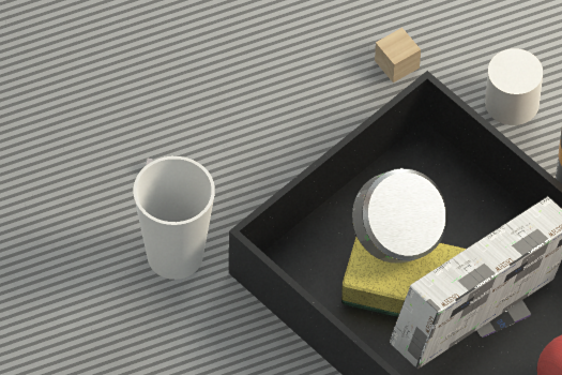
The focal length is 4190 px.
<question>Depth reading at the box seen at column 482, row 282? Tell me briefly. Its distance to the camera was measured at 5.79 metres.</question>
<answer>The stated value is 5.79 metres.</answer>
